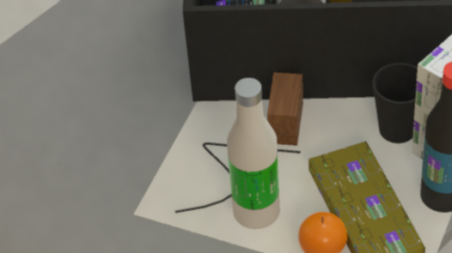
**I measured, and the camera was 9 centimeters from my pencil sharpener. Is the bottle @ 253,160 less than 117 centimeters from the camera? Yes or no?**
No

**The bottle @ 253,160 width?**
Approximately 6 centimeters.

